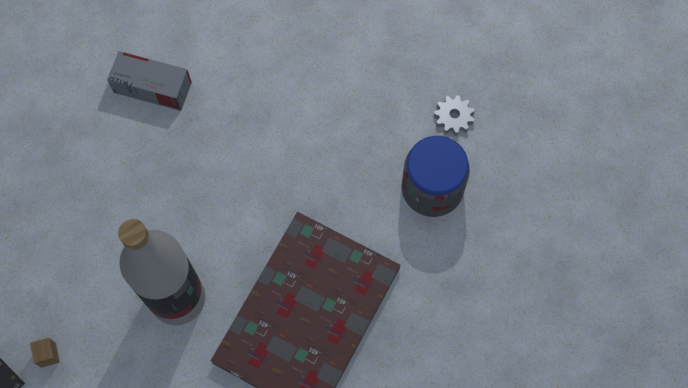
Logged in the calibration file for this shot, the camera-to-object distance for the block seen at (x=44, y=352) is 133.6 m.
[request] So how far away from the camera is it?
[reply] About 133.6 cm, going by the photo. Is 133.6 m a typo?
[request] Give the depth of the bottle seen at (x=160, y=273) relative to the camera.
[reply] 118.8 cm
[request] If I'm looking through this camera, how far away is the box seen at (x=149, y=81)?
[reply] 145 cm
